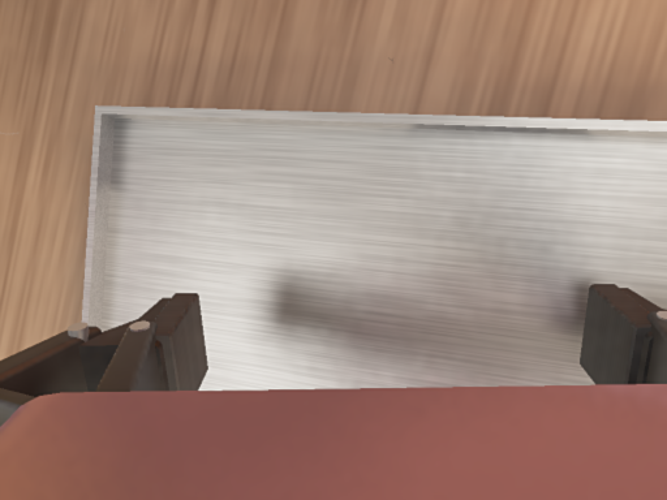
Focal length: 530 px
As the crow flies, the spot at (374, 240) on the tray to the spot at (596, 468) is 0.11 m.
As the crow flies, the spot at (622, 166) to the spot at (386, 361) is 0.09 m.
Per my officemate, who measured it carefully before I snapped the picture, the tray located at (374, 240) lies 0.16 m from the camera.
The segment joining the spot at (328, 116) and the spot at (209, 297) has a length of 0.07 m.
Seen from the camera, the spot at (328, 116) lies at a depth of 0.16 m.
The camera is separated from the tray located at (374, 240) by 0.16 m.
